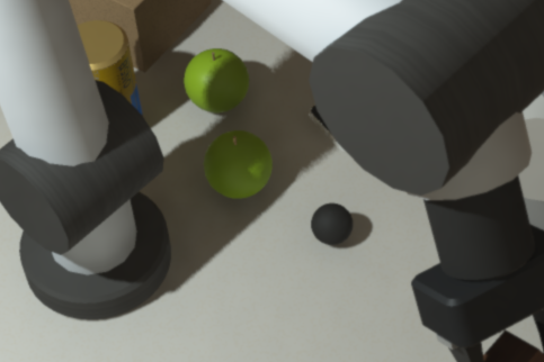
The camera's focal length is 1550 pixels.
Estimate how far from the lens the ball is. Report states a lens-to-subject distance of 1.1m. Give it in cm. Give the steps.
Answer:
Depth = 110.0 cm (given)
So the depth is 110.0 cm.
